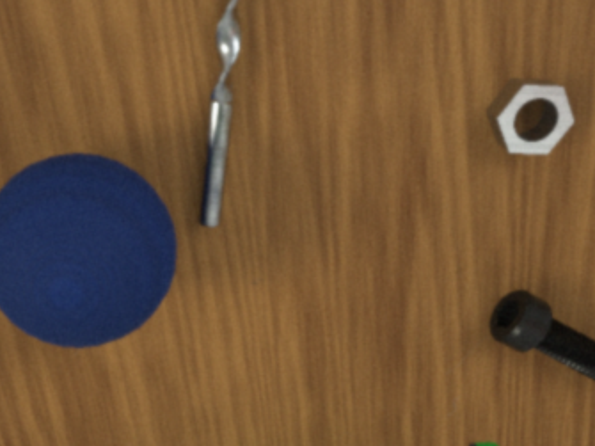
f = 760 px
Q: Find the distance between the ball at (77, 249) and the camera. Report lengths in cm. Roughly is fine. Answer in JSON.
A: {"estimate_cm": 15}
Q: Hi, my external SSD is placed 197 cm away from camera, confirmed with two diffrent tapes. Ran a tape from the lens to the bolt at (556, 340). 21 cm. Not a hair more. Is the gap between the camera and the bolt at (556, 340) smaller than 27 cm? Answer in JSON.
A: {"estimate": true}
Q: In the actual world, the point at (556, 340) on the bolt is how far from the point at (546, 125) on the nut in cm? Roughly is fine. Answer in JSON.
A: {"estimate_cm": 6}
